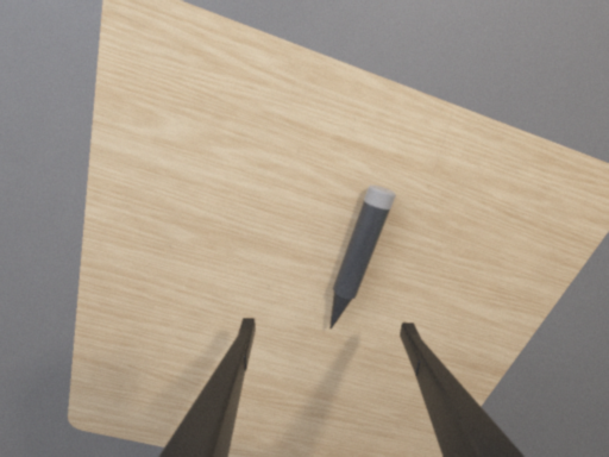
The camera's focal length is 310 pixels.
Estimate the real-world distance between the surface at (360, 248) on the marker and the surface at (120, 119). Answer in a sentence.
From the surface at (360, 248) on the marker to the surface at (120, 119) it is 0.161 meters.

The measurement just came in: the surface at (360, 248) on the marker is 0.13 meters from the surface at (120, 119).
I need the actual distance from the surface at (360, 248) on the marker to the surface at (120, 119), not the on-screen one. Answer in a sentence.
The direct distance between the surface at (360, 248) on the marker and the surface at (120, 119) works out to 0.13 meters.

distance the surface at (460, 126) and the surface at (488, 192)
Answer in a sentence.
From the surface at (460, 126) to the surface at (488, 192) it is 0.038 meters.

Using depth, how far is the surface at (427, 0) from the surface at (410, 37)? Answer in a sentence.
The Euclidean distance from the surface at (427, 0) to the surface at (410, 37) measures 0.014 meters.

